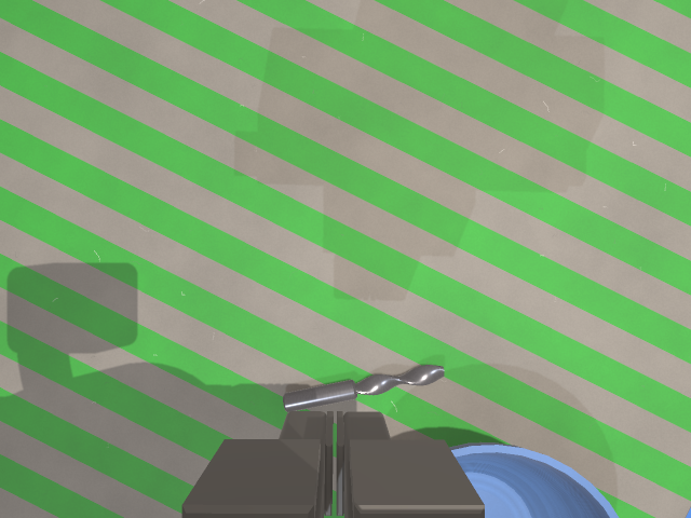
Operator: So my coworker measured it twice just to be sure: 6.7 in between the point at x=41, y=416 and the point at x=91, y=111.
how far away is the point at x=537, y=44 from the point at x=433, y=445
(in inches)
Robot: I get 9 in.
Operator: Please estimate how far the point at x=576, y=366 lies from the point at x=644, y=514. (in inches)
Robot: It comes to 3.5 in.
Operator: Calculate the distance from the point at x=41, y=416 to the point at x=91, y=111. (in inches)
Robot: 6.7 in, going by the figure you gave.
